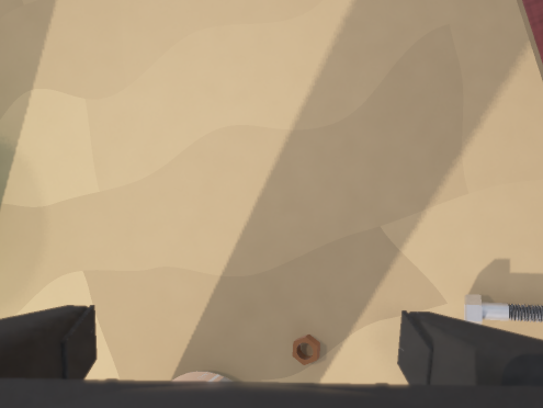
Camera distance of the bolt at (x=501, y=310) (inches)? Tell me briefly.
6.6 inches or so.
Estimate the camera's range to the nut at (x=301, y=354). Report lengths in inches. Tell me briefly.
Estimated at 7.7 inches.
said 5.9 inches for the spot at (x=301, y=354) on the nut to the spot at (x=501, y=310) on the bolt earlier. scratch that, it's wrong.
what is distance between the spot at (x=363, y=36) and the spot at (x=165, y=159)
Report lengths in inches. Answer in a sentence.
It's about 3.8 inches.
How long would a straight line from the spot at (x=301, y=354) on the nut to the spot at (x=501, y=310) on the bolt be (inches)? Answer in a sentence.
I'd say 2.9 inches.
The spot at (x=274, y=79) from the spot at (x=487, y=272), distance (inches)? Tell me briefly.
~4.2 inches
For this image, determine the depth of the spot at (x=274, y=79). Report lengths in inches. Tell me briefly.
Depth: 8 inches.
